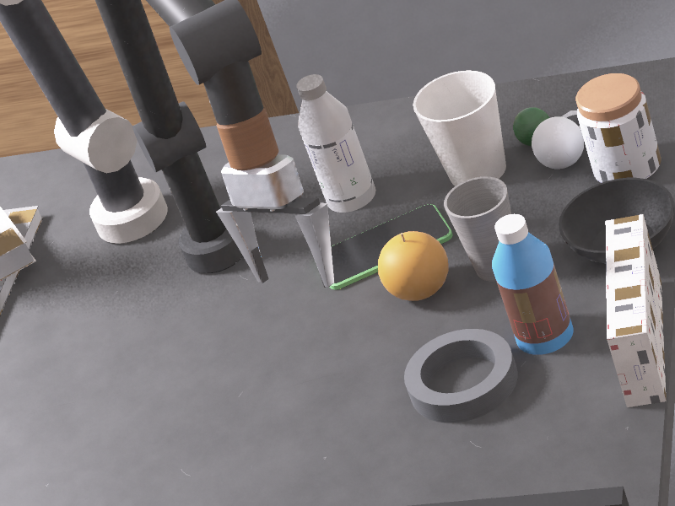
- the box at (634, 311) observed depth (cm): 207
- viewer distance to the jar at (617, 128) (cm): 231
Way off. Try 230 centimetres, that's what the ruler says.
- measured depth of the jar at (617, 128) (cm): 230
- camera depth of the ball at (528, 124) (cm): 243
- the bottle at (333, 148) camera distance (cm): 241
